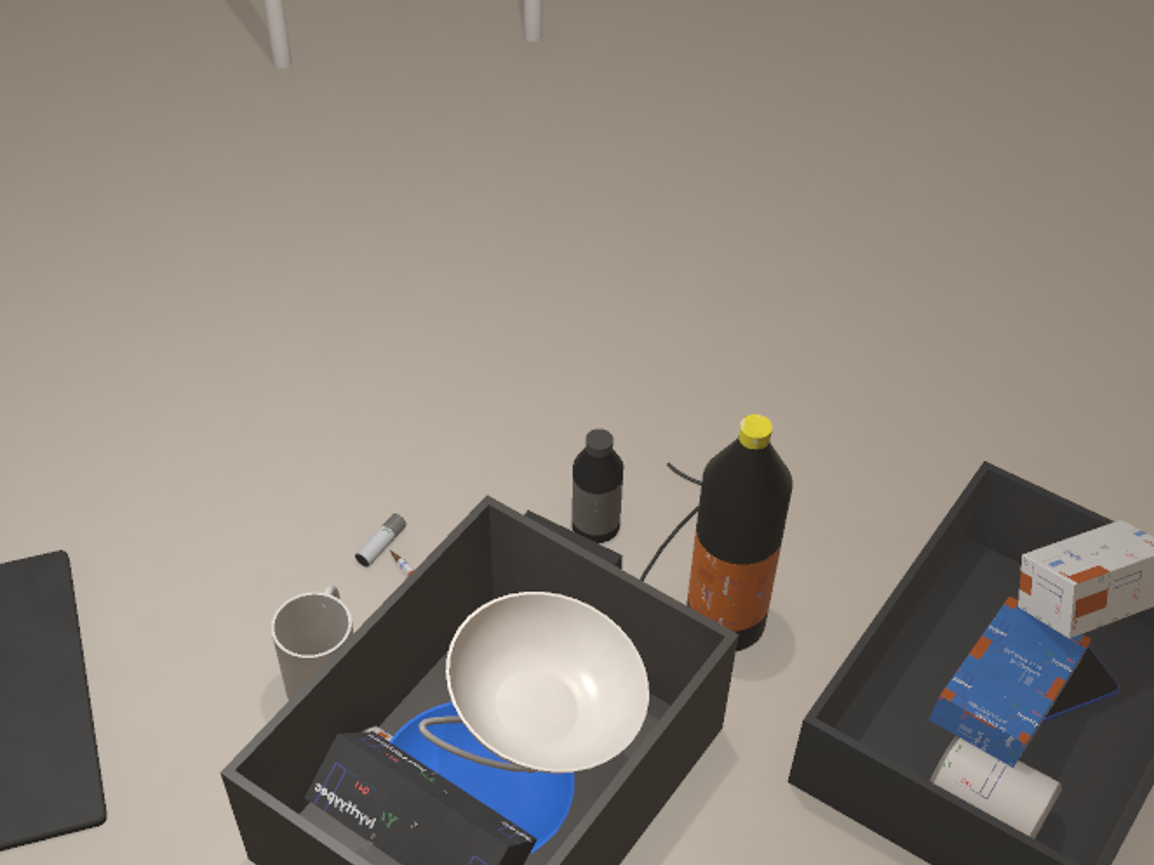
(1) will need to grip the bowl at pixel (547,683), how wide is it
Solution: Close to 0.6 ft.
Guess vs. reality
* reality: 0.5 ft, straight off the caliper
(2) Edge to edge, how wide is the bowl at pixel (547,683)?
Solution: You said it's 0.5 ft.
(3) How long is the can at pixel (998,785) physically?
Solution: It's 0.3 ft long.
